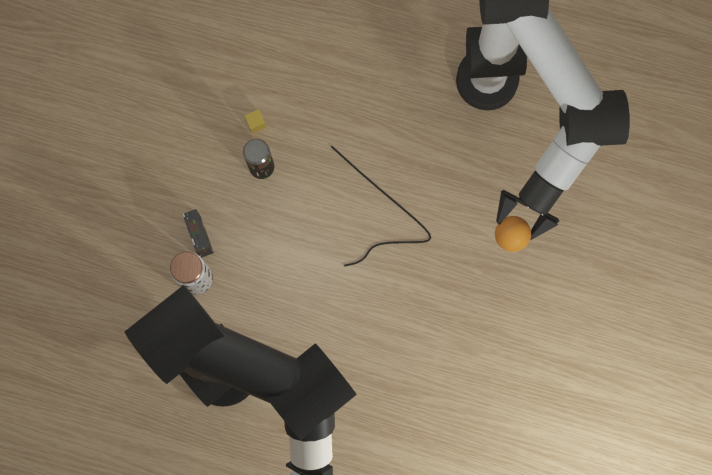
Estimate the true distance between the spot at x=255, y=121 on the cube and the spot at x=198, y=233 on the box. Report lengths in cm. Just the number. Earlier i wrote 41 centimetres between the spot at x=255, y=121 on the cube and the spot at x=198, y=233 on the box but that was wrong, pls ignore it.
27
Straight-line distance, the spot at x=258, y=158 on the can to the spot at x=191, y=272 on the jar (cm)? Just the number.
26
